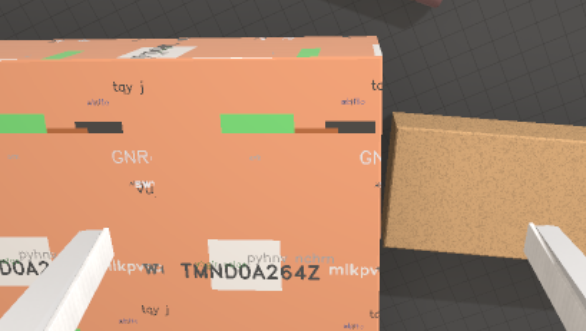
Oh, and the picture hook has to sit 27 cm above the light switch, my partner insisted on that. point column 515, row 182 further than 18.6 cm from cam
Yes.
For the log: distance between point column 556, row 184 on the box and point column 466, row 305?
~8.9 cm.
